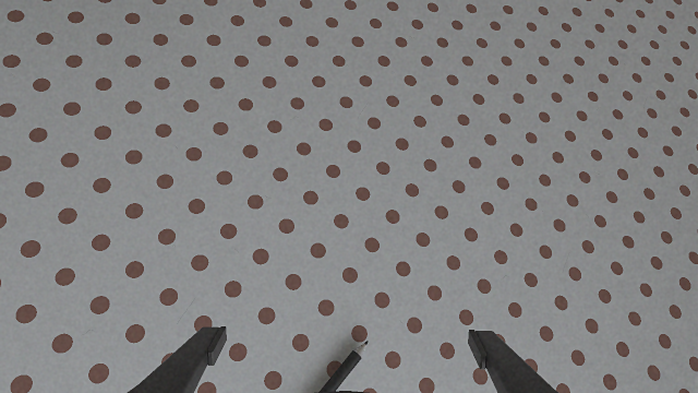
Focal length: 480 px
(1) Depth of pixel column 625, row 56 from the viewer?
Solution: Around 51.1 cm.
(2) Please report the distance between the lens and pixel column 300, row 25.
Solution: Depth: 43.3 cm.
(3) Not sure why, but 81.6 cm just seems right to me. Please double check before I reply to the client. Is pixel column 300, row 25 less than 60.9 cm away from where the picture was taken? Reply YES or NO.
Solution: YES.
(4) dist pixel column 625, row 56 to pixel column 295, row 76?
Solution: roughly 36.1 cm
